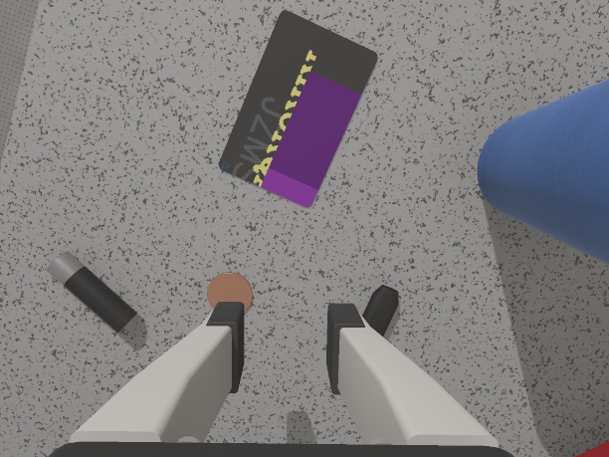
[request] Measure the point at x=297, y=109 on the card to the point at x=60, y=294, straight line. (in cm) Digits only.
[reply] 16.5
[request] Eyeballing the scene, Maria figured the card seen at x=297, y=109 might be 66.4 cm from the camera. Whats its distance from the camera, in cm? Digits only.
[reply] 21.3
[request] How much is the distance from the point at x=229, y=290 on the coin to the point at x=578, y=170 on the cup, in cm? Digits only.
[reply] 16.6
